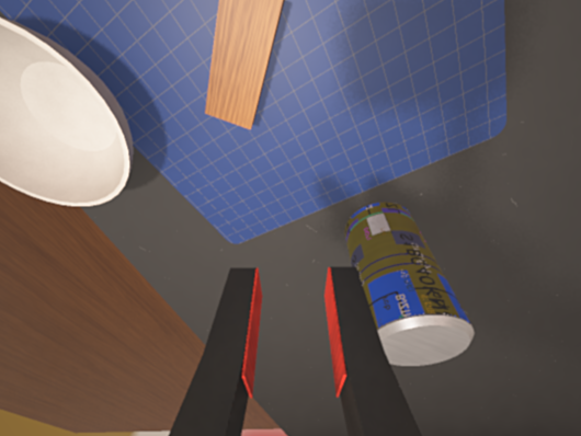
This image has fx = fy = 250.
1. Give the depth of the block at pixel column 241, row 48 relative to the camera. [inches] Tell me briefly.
Around 6 inches.
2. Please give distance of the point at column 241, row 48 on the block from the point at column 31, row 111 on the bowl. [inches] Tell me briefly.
Looks like 6.6 inches.
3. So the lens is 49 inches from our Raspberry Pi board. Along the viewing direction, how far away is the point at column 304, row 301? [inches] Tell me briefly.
13.5 inches or so.
